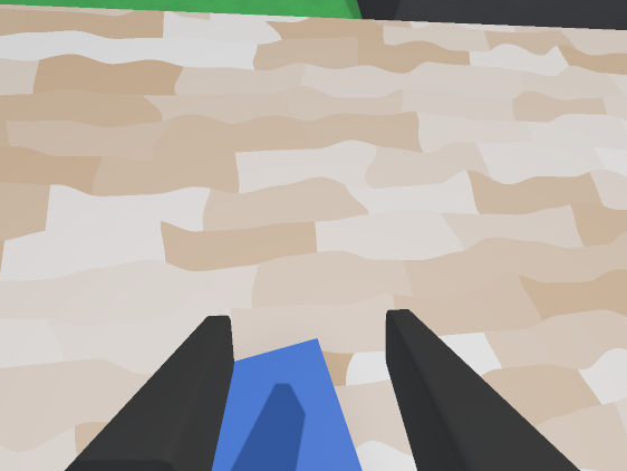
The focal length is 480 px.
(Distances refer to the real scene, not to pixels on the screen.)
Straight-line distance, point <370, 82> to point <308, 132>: 6 cm.
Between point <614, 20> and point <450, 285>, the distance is 162 cm.
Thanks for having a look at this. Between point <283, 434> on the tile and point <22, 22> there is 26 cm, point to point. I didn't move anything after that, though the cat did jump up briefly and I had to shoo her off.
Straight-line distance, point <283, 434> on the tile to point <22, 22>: 26 cm.
